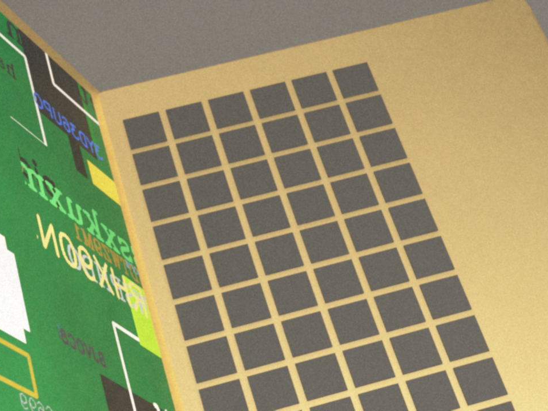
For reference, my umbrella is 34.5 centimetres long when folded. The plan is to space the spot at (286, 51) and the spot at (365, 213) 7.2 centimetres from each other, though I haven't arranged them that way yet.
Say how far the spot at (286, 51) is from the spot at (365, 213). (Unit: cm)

Straight line: 9.2 centimetres.

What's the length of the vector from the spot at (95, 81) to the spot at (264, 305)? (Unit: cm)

I'd say 14.7 centimetres.

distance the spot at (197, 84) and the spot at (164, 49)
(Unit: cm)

3.6 centimetres

